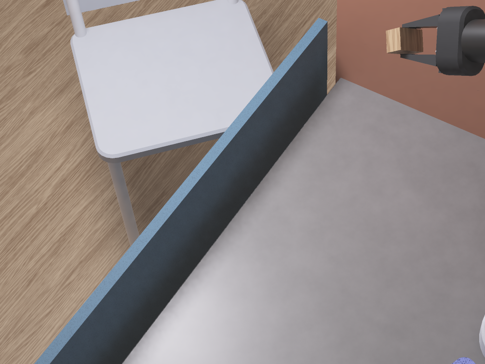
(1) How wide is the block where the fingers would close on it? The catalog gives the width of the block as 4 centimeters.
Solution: 4 centimeters
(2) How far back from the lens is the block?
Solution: 157 centimeters
